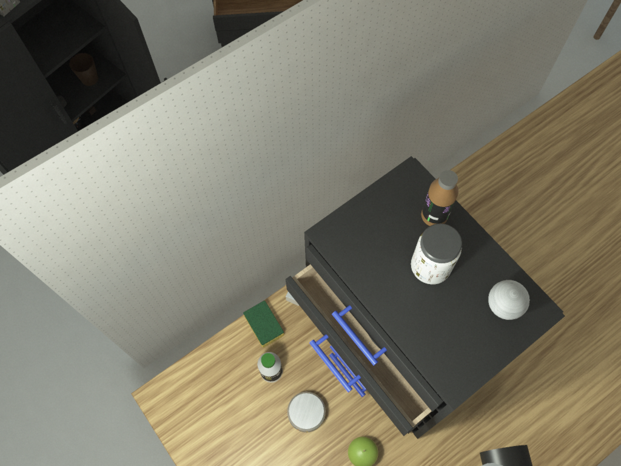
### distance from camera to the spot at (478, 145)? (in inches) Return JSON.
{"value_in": 102.2}

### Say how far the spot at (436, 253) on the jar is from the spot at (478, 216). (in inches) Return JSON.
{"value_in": 26.1}

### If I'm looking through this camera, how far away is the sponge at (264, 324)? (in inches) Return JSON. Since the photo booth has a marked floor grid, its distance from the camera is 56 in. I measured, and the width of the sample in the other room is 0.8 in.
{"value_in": 56}

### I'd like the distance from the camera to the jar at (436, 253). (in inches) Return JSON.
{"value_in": 38.5}

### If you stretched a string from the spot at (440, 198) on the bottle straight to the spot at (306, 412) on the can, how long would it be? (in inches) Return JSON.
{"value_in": 22.4}

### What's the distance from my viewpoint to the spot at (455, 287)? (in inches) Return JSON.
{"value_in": 42}

